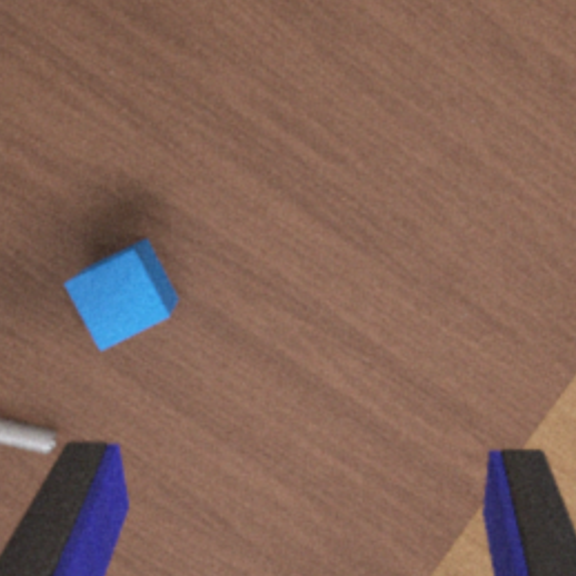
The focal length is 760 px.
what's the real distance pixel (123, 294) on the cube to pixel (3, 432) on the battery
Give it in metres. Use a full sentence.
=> The 3D distance between pixel (123, 294) on the cube and pixel (3, 432) on the battery comes to 0.091 m.
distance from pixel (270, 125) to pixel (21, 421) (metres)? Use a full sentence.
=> Going straight from pixel (270, 125) to pixel (21, 421) covers 0.178 m.
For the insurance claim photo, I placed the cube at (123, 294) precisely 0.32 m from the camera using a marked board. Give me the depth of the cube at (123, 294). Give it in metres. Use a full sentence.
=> In camera coordinates, the cube at (123, 294) has a depth of 0.32 m.
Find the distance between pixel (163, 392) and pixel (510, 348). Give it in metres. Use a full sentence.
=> The 3D distance between pixel (163, 392) and pixel (510, 348) comes to 0.164 m.
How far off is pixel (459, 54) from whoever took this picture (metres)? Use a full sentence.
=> The camera is separated from pixel (459, 54) by 0.331 m.
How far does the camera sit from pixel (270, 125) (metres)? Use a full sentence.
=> Measured from the camera, pixel (270, 125) is 0.337 m away.
